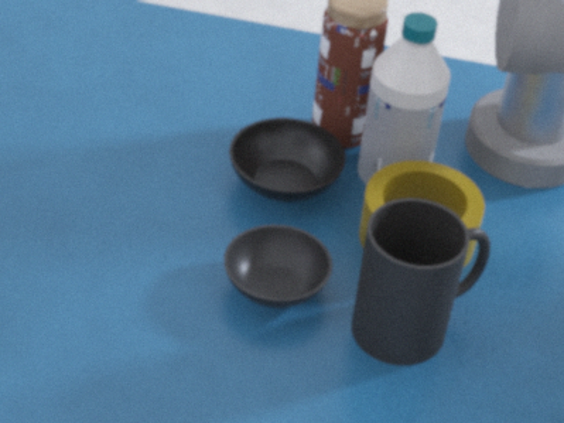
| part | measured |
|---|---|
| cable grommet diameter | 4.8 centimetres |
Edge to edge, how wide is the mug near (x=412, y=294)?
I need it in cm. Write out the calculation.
Distance: about 89.5 cm
Edge pixels: (362, 258), (453, 304)
Span in the image = sqrt((453 - 362)^2 + (304 - 258)^2) = 102 px
Focal length: about 1140 px
Real span = distance * span in the image / focal length = 89.5 * 102 / 1140 = 8.0 cm
